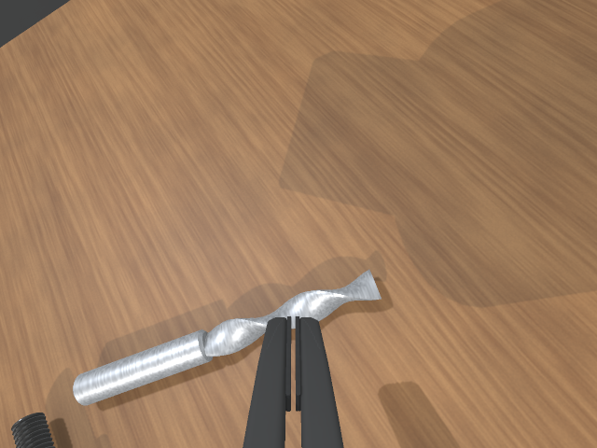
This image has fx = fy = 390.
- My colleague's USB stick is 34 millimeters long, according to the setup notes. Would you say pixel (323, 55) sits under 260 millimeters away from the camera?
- Yes.
